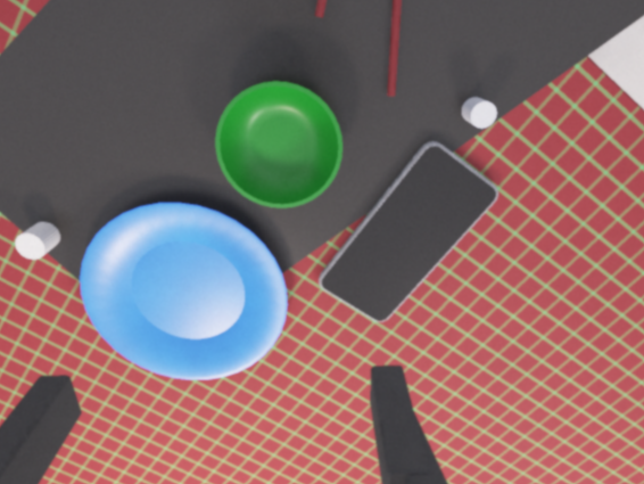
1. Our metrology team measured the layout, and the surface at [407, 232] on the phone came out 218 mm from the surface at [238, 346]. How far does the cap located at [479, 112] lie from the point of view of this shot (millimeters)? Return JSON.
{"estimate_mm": 381}
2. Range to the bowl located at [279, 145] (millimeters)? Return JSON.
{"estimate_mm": 416}
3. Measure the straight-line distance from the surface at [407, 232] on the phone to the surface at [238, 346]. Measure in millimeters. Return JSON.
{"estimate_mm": 218}
